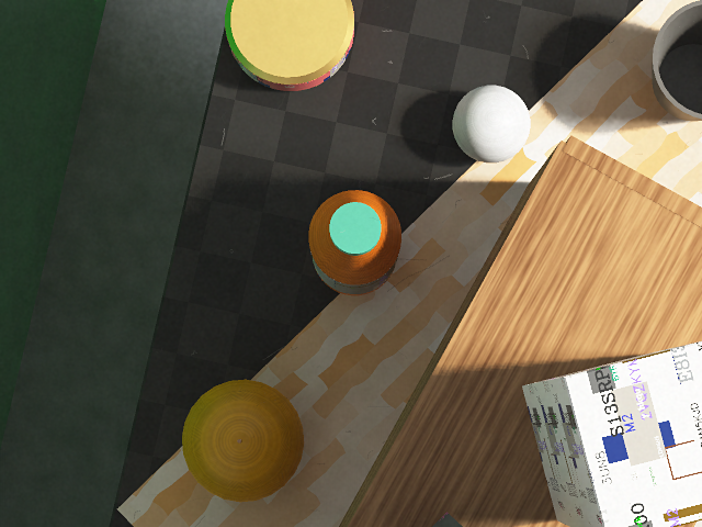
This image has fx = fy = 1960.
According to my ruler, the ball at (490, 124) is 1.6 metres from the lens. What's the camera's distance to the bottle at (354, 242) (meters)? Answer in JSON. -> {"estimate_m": 1.439}
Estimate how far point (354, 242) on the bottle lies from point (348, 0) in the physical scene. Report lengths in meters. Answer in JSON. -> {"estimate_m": 0.28}
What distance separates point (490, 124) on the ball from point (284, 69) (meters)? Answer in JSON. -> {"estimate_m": 0.178}
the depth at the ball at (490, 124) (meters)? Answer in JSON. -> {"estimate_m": 1.6}
